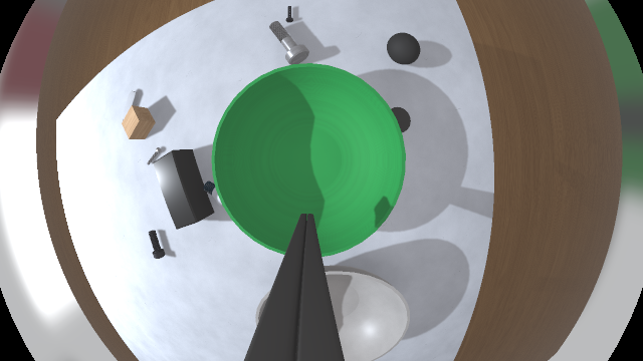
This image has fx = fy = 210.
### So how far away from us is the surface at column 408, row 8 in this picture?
17.1cm

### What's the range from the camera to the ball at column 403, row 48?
15.3cm

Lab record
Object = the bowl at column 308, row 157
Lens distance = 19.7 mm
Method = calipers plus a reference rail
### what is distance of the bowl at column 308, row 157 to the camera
19.7 mm can't be right. It looks like about 19.7cm.

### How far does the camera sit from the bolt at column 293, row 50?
16.5cm

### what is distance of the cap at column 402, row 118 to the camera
17.7cm

